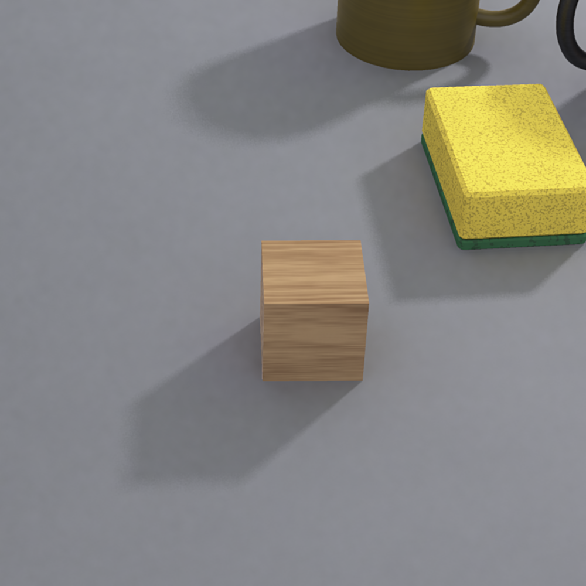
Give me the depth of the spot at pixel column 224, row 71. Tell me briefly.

Somewhere near 826 mm.

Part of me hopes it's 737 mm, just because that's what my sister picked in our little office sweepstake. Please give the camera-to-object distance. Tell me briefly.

About 826 mm from the camera.

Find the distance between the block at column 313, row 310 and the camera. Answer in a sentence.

It's 593 mm away.

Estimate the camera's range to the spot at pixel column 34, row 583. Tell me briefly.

Around 527 mm.

